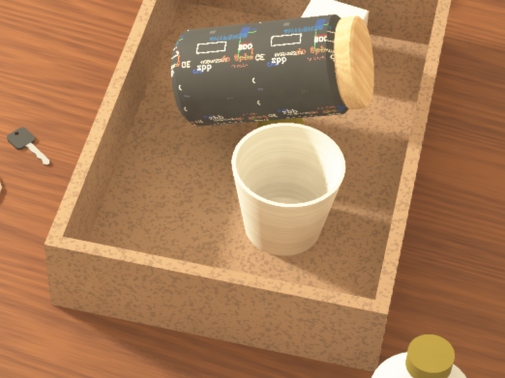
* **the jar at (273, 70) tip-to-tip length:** 6.5 inches
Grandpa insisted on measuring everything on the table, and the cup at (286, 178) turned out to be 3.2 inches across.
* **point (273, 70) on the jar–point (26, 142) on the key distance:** 9.1 inches
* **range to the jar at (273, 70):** 44.6 inches
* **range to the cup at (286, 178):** 46.2 inches
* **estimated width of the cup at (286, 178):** 3.2 inches
